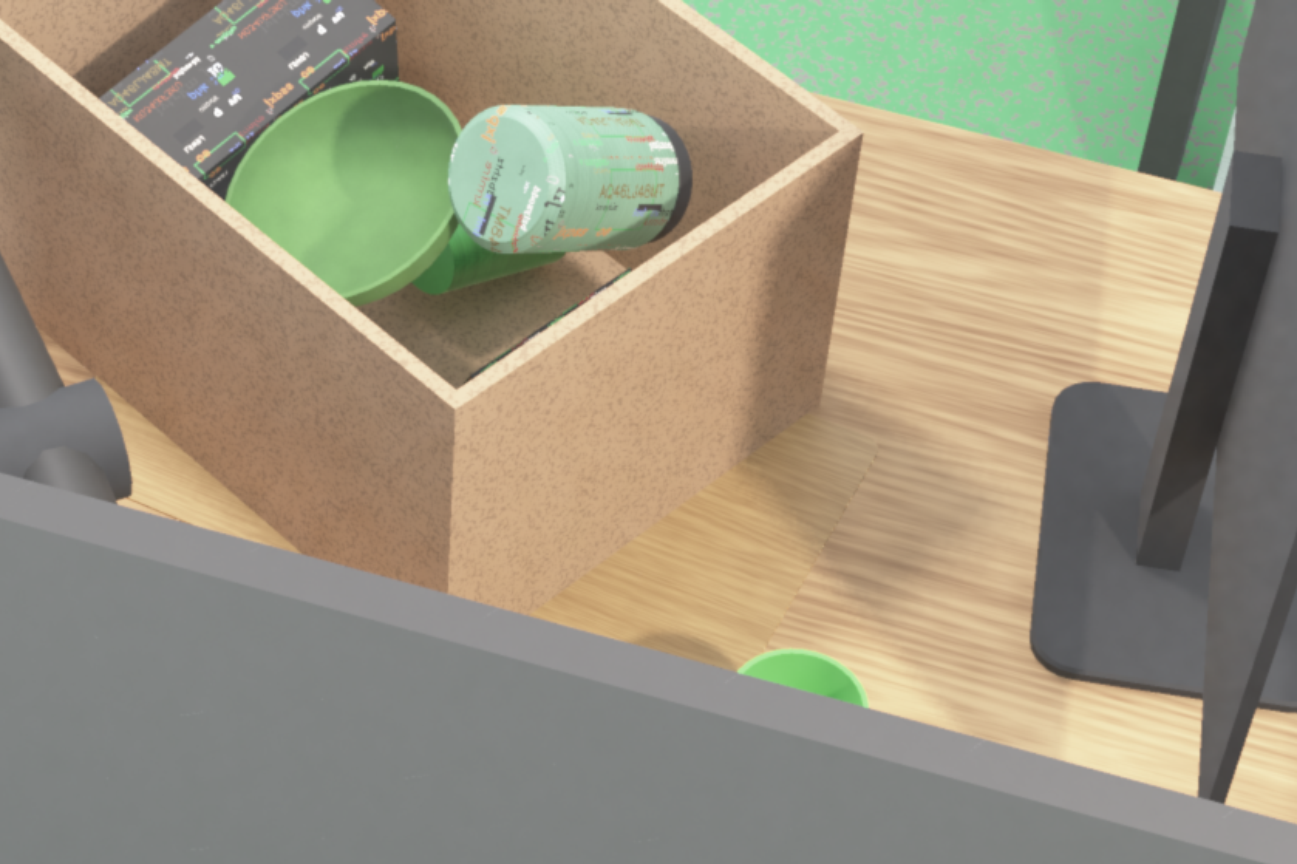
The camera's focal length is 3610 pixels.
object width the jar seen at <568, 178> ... 7cm
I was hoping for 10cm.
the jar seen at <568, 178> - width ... 7cm
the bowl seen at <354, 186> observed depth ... 200cm
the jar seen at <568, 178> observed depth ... 186cm
